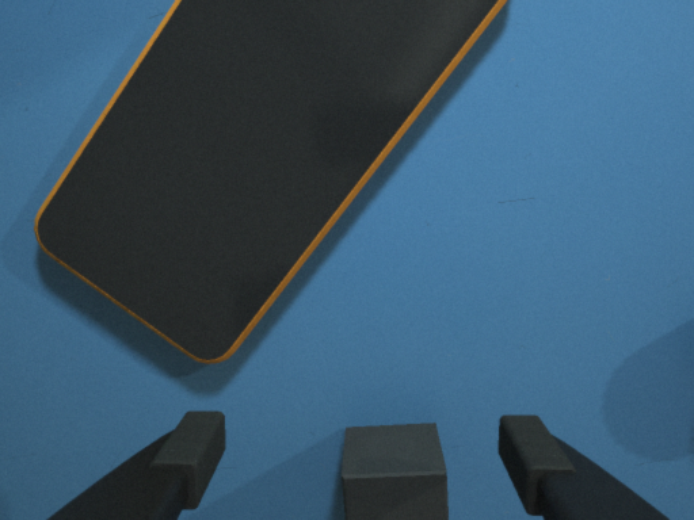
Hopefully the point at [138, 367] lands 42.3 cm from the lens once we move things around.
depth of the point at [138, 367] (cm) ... 19.9
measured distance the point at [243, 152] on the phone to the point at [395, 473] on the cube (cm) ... 10.4
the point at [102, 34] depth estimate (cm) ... 17.7
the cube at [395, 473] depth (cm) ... 17
